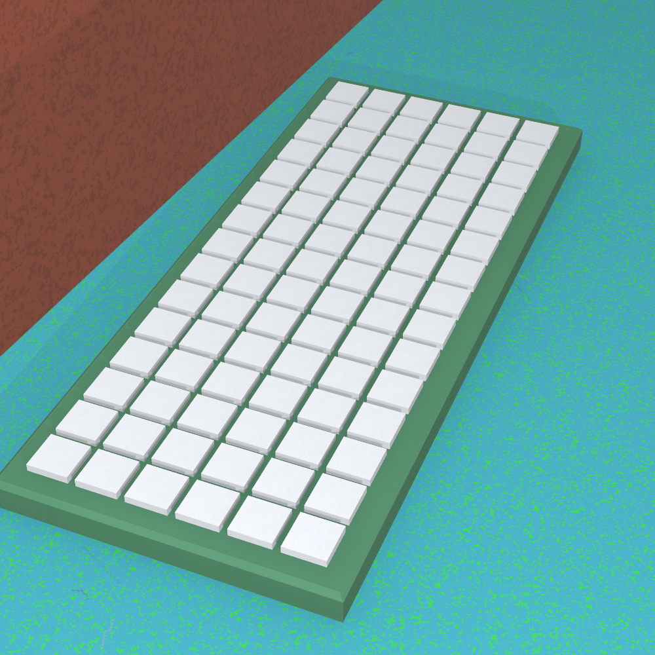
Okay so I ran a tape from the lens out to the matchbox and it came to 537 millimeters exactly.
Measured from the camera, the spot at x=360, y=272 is 537 millimeters away.
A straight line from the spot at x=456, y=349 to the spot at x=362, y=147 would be 141 millimeters long.
